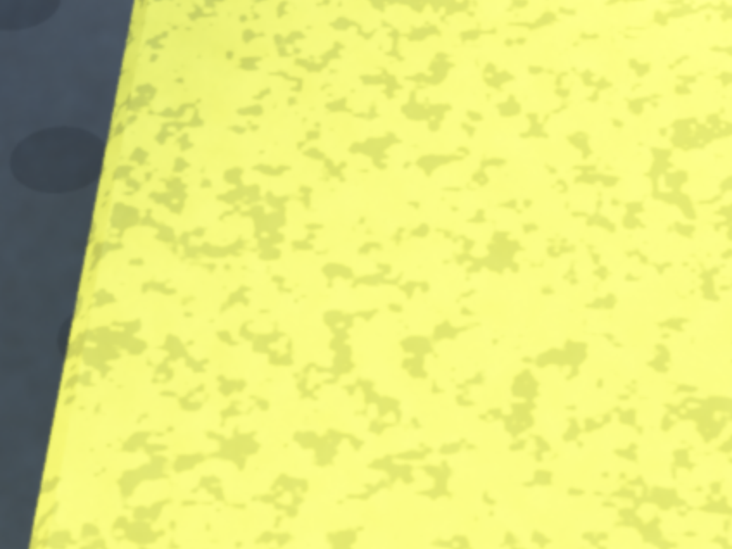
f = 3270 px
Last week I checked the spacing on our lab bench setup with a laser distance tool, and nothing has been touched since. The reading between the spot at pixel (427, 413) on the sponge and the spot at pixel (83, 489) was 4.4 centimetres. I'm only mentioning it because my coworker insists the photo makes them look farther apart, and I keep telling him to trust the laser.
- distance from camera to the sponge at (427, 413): 41.1 centimetres
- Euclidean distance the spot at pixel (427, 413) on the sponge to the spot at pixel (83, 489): 4.4 centimetres
